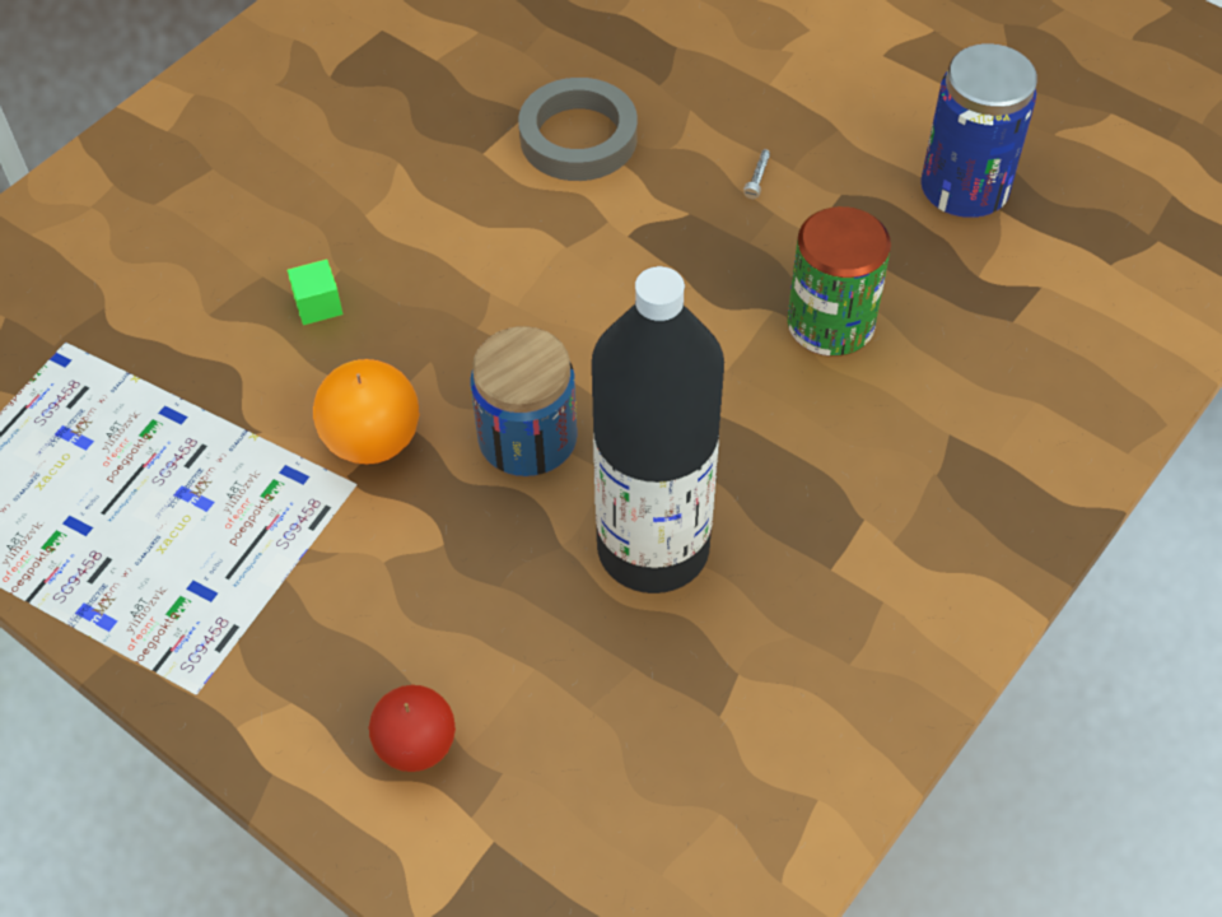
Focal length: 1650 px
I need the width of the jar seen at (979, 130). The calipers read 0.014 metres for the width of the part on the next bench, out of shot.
0.08 metres
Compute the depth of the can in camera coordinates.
1.3 metres
